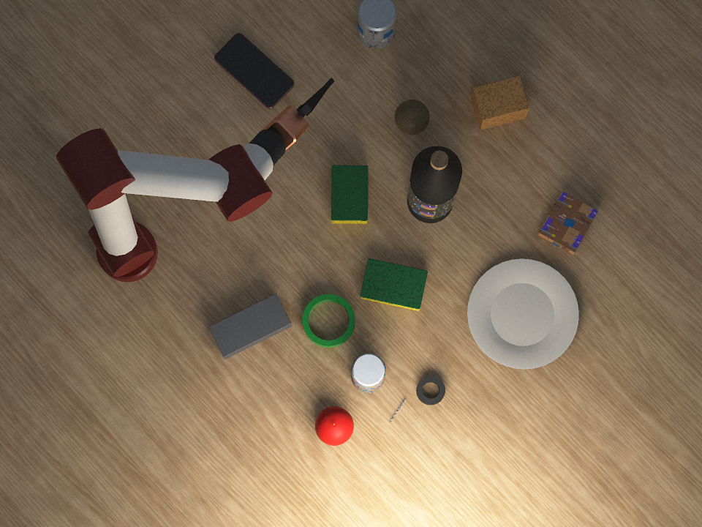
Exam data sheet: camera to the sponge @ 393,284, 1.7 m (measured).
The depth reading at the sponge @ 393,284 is 1.7 m.
